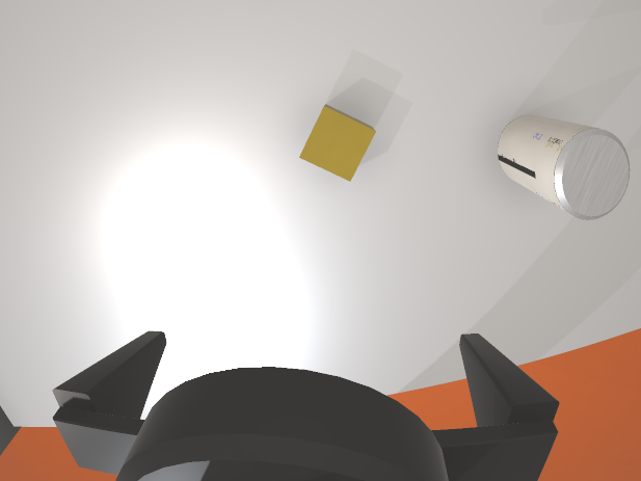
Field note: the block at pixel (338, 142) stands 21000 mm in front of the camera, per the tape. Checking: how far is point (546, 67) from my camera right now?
341 mm
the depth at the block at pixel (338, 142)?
I think there's been a mix-up: it looks like 332 mm, not 21000 mm.
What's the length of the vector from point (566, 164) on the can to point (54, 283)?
512 mm
